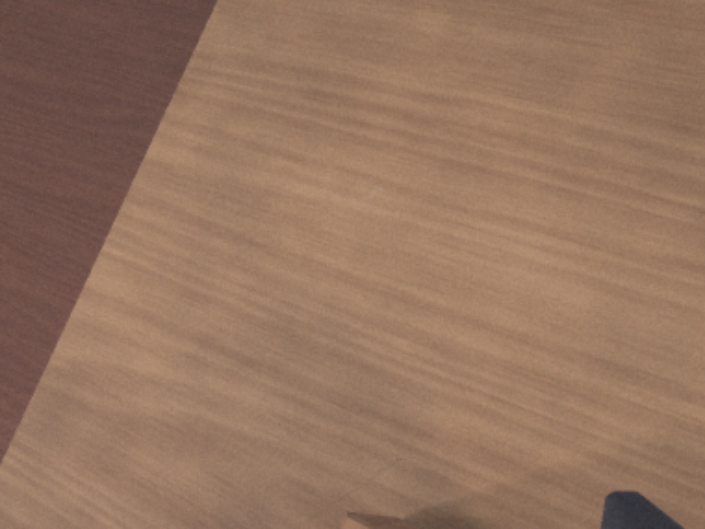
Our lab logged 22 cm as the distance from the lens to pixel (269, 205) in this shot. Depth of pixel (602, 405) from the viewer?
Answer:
around 17.2 cm
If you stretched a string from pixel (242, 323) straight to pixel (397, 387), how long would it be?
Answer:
around 4.7 cm
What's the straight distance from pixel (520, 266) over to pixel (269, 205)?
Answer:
around 7.1 cm
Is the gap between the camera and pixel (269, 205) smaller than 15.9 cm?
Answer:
no
